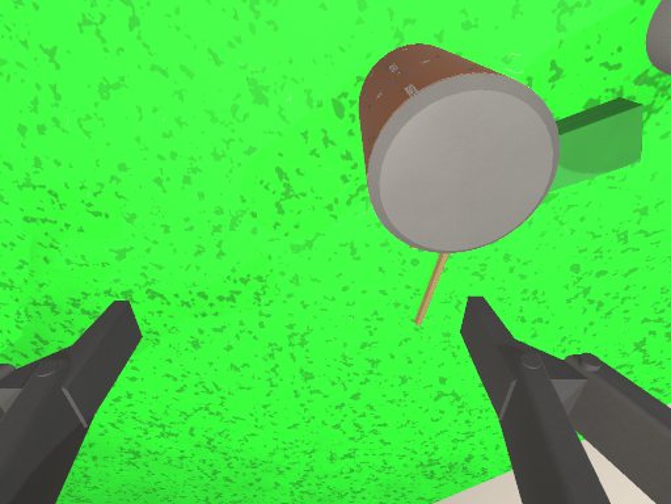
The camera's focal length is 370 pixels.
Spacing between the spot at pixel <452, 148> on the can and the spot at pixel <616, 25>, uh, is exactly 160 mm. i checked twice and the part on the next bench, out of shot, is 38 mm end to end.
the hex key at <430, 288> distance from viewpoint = 283 mm
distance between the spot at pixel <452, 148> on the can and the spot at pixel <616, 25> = 160 mm
